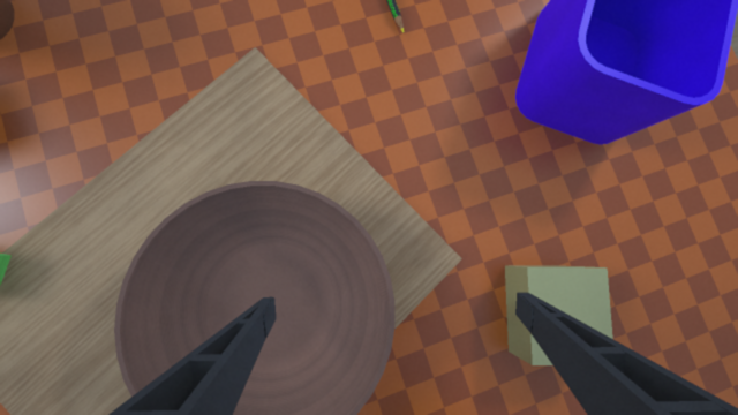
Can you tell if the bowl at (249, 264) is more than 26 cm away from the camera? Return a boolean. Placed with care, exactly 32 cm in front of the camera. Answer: True
